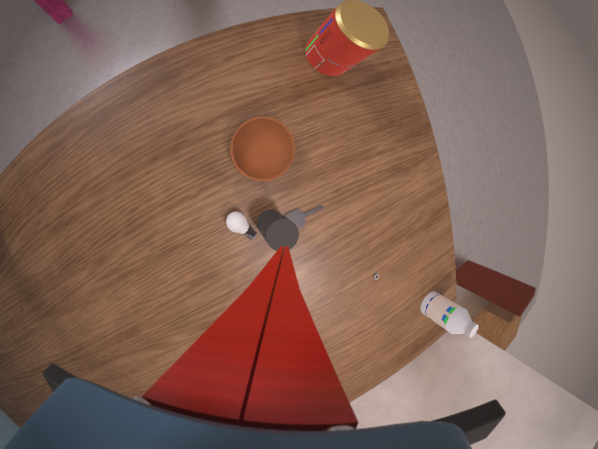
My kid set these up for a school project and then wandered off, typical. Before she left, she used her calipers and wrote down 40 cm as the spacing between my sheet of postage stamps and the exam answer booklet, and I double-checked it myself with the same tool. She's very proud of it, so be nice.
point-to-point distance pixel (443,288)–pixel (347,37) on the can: 54.3 cm
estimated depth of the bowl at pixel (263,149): 31 cm
